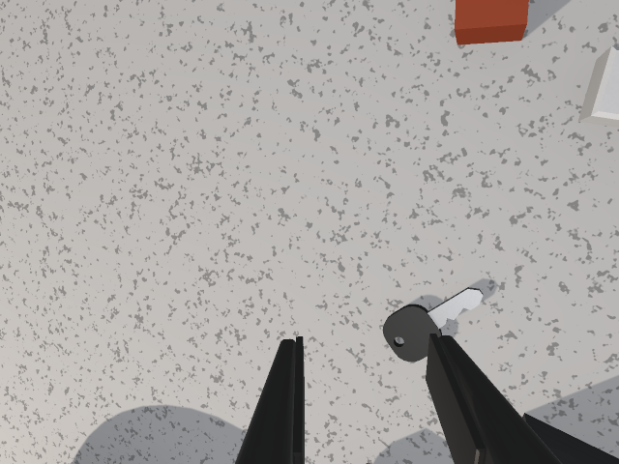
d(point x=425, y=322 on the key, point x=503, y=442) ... 11.7 cm
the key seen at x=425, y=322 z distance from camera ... 17.7 cm
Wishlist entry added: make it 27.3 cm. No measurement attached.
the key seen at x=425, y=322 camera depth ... 17.7 cm
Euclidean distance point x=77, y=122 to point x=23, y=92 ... 3.5 cm
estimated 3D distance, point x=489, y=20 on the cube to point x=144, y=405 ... 21.7 cm
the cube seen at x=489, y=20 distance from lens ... 14.2 cm
